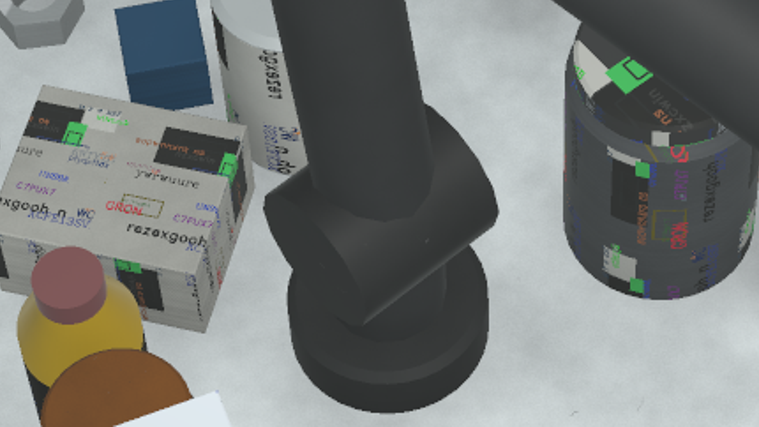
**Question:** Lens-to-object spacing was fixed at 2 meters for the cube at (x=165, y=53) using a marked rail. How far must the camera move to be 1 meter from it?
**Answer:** It works out to 1 meter.

